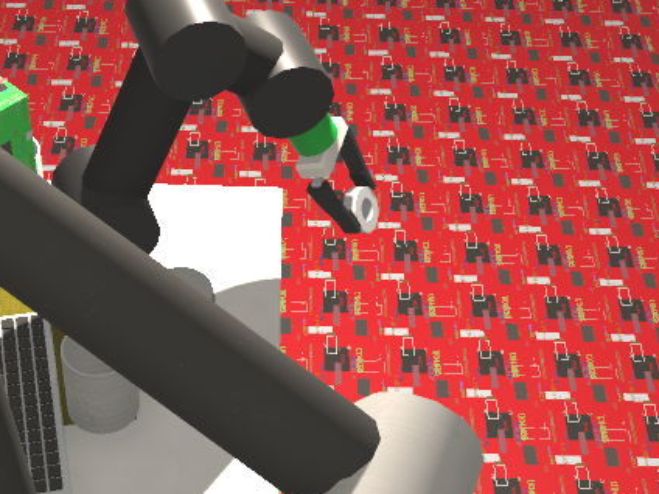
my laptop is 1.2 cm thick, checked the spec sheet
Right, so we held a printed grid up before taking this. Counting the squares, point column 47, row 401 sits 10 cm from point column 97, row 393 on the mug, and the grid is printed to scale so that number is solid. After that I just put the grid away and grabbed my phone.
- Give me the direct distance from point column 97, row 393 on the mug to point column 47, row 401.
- 10 cm
